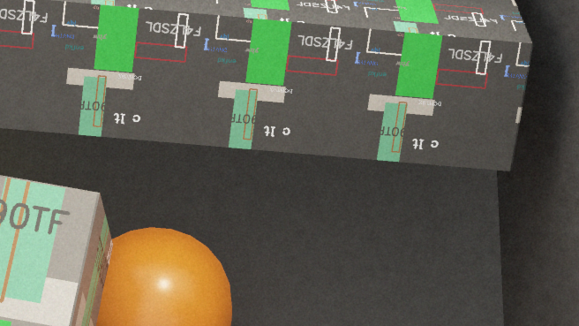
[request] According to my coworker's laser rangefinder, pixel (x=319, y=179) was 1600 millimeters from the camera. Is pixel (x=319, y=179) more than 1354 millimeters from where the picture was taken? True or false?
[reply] true
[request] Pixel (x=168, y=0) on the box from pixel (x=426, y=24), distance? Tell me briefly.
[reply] Measured in 3D, the distance from pixel (x=168, y=0) on the box to pixel (x=426, y=24) is 143 millimeters.
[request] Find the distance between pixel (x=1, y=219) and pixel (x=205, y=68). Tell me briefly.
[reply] The distance from pixel (x=1, y=219) to pixel (x=205, y=68) is 144 millimeters.
